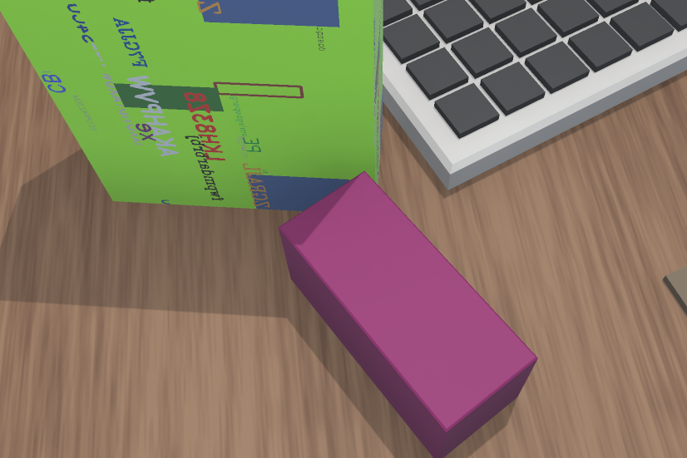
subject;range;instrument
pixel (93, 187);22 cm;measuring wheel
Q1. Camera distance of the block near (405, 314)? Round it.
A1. 17 cm

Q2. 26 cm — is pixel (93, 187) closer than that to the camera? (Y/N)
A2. Y

